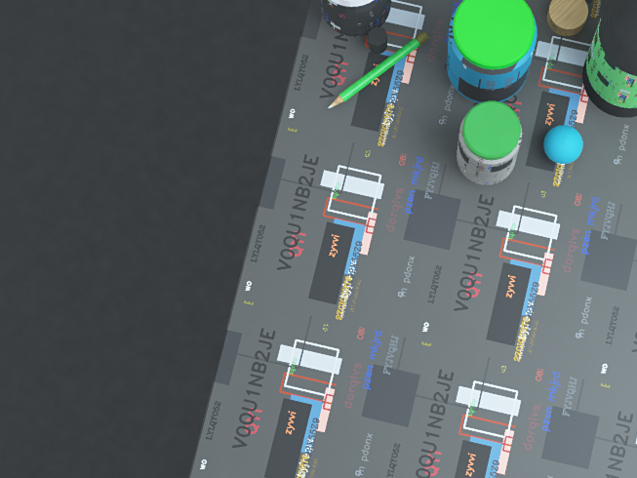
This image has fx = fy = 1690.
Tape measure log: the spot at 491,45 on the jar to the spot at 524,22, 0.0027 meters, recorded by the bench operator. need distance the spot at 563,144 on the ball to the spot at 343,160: roughly 0.23 meters
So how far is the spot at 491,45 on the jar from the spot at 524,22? It looks closer to 0.04 meters, so I'd double-check that 0.0027 meters.
